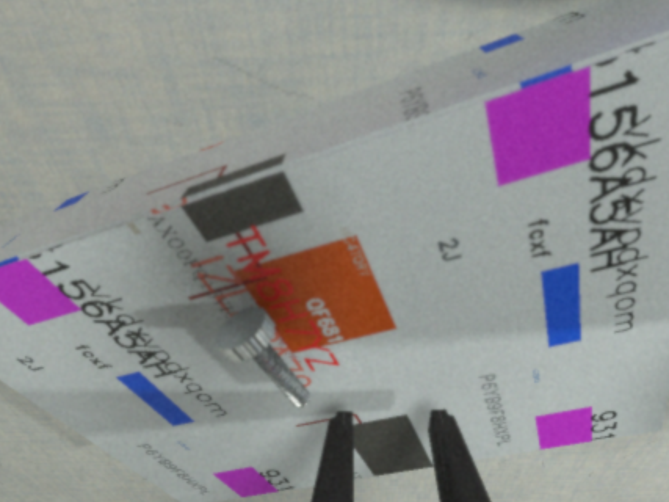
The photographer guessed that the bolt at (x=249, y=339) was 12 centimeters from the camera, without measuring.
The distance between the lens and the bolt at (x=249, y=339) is 9.8 centimeters.
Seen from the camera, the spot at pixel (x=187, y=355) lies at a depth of 12.3 centimeters.
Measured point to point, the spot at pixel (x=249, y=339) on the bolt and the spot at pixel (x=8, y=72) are 9.4 centimeters apart.
